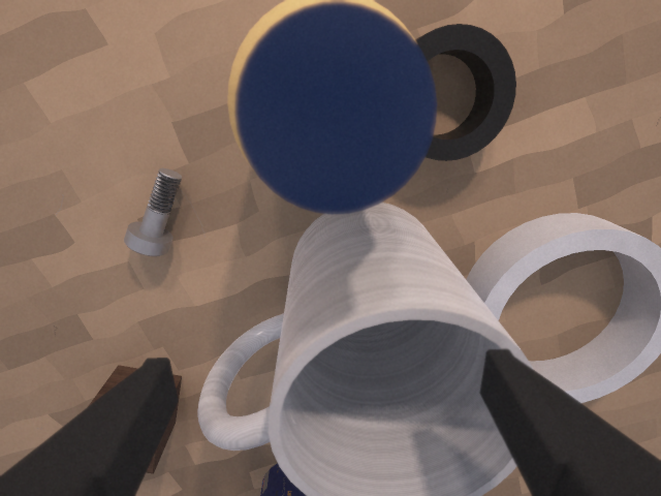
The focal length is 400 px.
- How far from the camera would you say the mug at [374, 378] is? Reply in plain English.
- Seen from the camera, the mug at [374, 378] lies at a depth of 6.9 inches.
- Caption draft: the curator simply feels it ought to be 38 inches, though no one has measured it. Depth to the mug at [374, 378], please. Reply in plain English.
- The mug at [374, 378] has a depth from the camera of 6.9 inches.
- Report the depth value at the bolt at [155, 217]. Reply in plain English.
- The distance between the lens and the bolt at [155, 217] is 6.7 inches.
